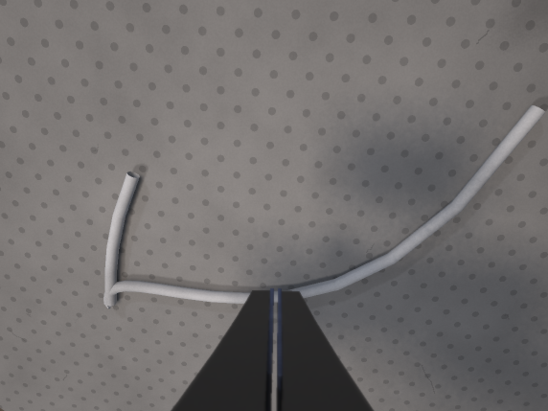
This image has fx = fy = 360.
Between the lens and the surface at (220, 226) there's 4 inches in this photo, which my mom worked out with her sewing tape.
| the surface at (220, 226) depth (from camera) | 4 inches |
